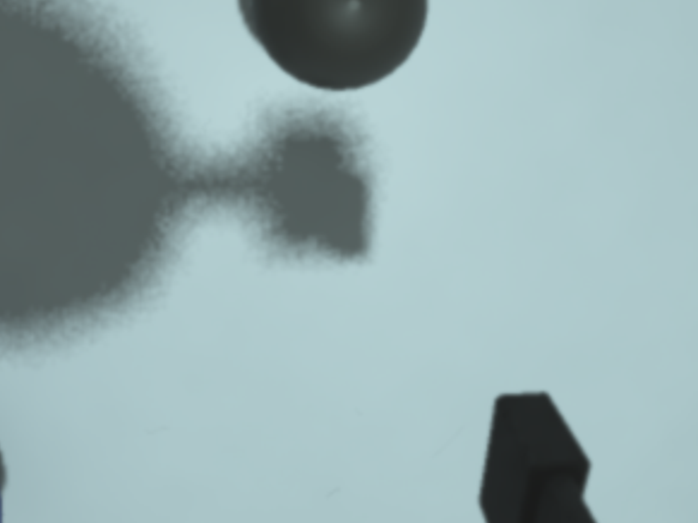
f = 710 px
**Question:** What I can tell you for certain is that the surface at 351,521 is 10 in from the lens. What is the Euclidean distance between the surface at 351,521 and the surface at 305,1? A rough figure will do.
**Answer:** 7 in.

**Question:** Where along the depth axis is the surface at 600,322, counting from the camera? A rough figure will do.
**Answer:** 9 in.

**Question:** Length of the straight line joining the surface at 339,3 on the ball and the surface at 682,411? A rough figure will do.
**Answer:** 9 in.

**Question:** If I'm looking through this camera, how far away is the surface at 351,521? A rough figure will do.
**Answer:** 10 in.

